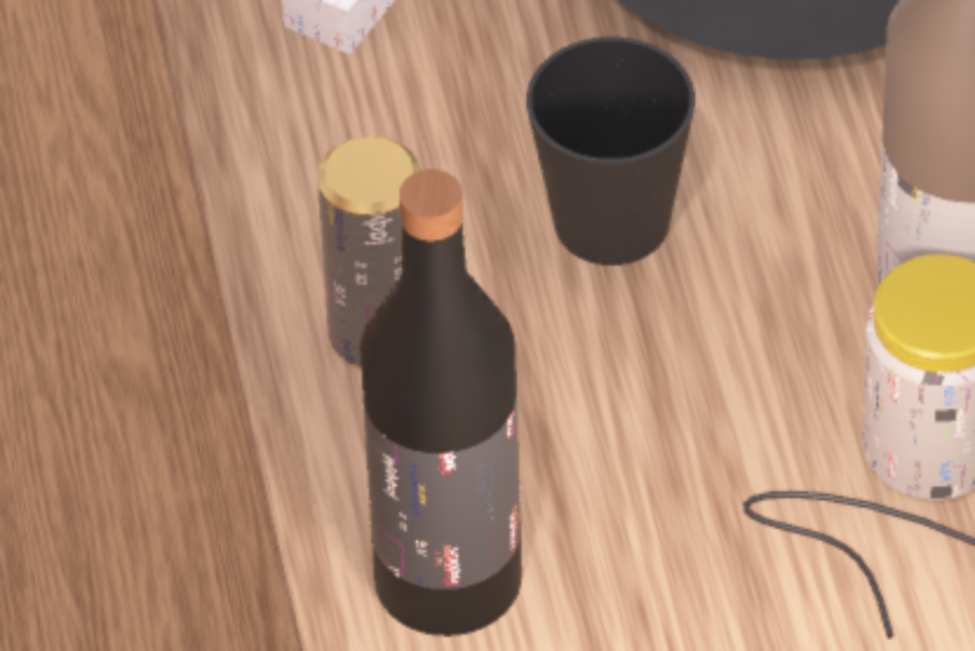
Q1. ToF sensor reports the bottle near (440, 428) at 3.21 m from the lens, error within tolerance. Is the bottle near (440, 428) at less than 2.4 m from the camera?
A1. No

